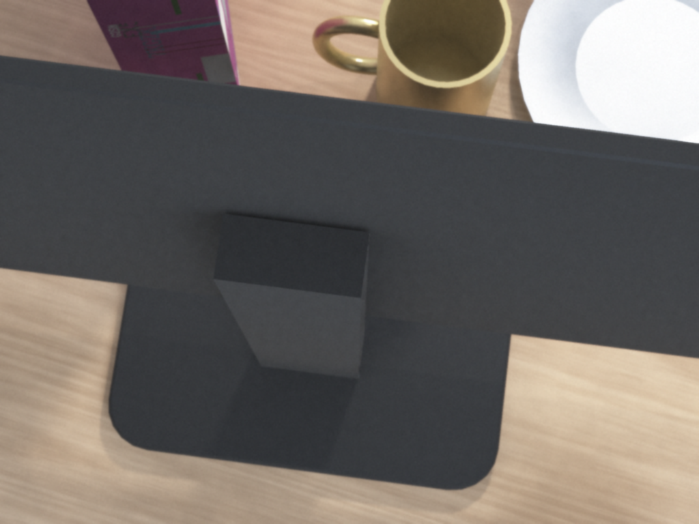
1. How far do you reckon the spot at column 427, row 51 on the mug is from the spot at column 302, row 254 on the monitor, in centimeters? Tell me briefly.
Roughly 33.5 cm in a straight line.
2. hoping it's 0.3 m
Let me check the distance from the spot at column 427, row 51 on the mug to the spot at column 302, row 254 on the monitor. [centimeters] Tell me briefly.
Close to 33.5 cm.
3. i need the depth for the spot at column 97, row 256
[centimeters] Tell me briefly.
Approximately 65 cm.
